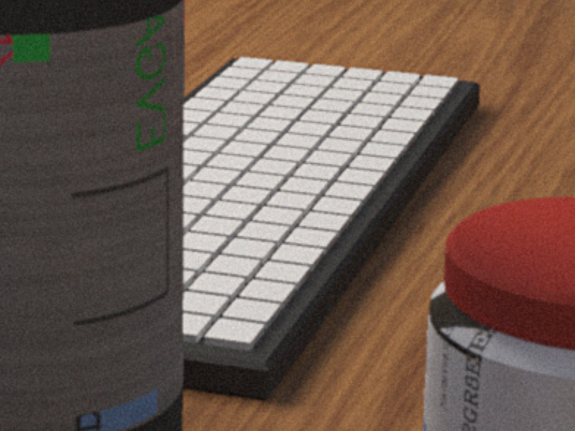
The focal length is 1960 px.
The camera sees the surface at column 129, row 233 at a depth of 52 cm.
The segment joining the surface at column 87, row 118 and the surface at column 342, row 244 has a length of 26 cm.
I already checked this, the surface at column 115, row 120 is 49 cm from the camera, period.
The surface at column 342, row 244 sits 73 cm from the camera.
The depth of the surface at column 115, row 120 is 49 cm.
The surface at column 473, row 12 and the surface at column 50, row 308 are 66 cm apart.
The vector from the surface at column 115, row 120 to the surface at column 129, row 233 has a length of 3 cm.
